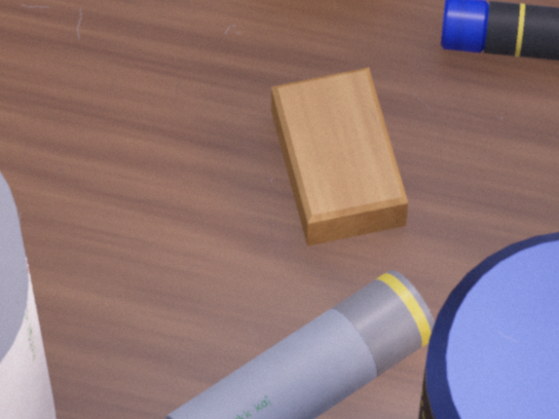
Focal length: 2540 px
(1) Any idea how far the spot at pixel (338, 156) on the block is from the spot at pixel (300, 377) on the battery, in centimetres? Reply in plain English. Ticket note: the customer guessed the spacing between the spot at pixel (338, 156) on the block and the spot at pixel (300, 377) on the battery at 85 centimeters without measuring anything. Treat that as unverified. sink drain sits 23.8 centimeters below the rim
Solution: That's roughly 6.6 centimeters.
